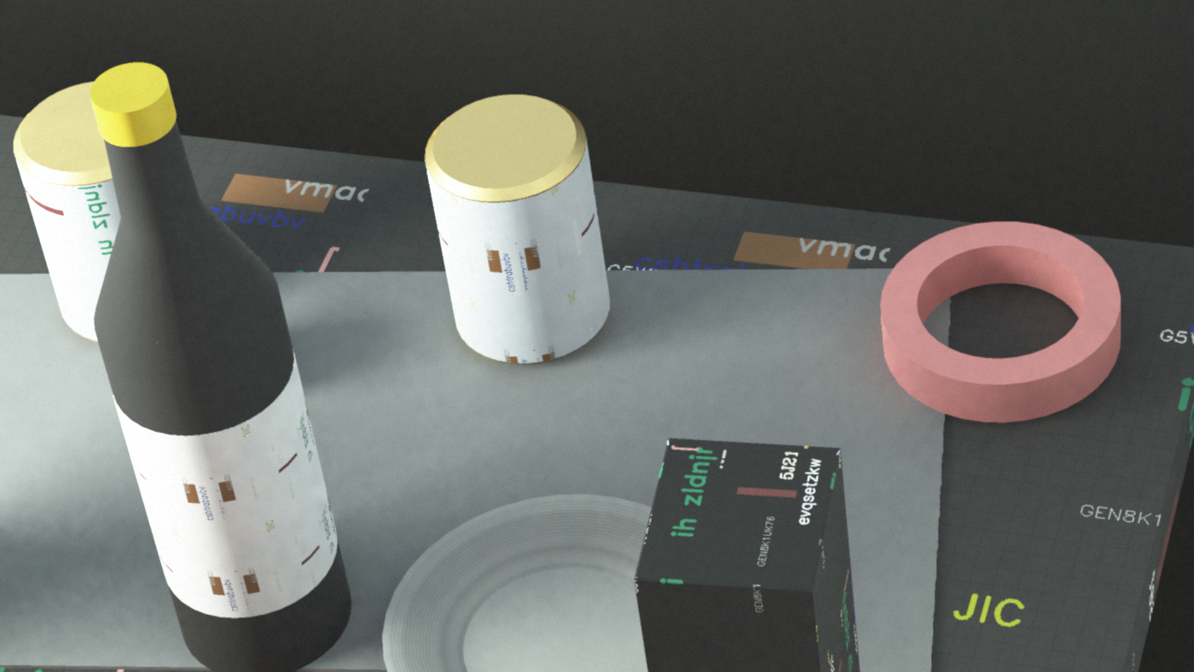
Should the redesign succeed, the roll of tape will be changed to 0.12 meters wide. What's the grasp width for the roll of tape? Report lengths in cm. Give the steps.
Distance from the camera ≈ 157.0 cm
Edge pixels: (882, 321), (1120, 321)
Size in the image = 1120 − 882 = 238 px
Focal length ≈ 3450 px
Actual size = distance from the camera × size in the image ÷ focal length = 157.0 × 238 ÷ 3450 = 10.8 cm
